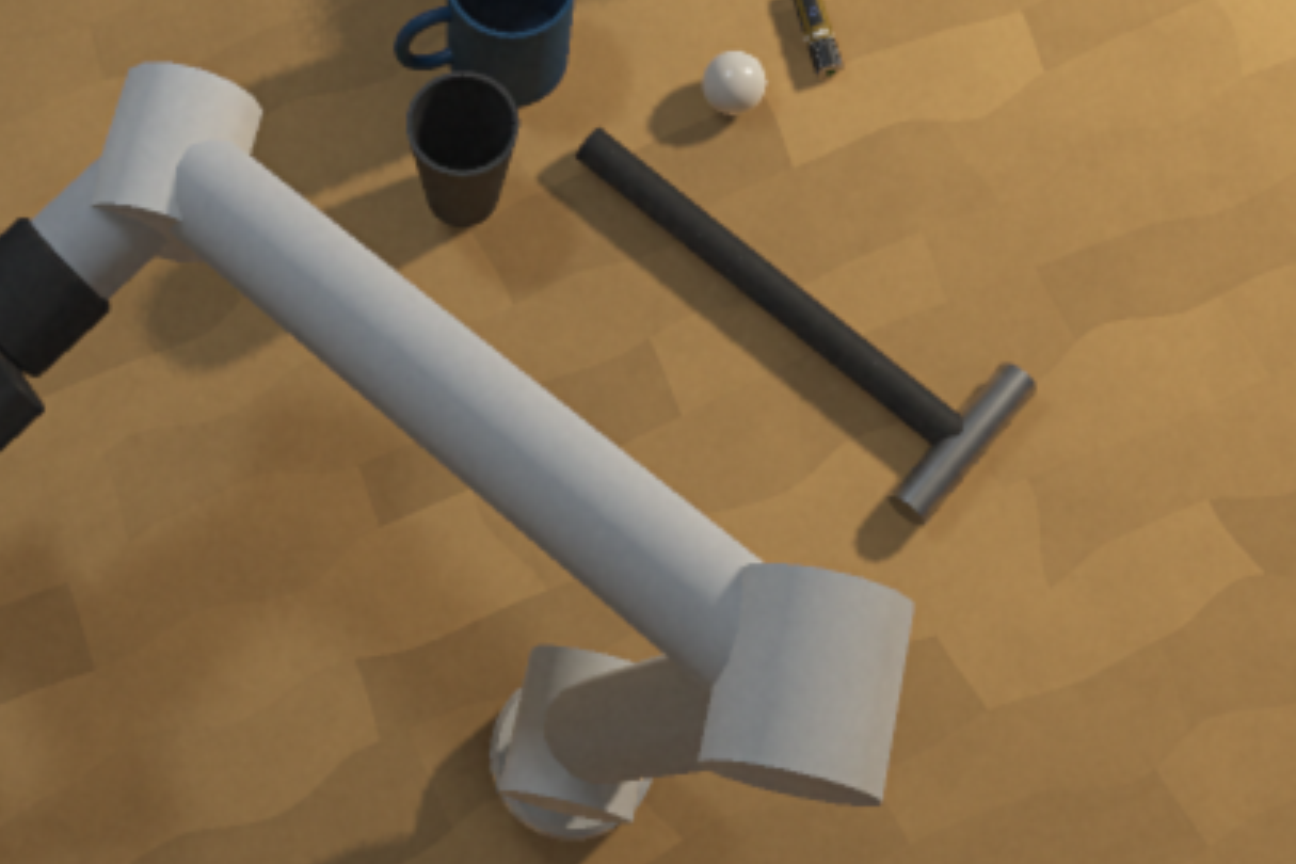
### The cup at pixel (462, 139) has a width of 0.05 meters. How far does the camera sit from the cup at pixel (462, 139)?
That's 1.03 meters.

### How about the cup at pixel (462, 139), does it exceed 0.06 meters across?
No

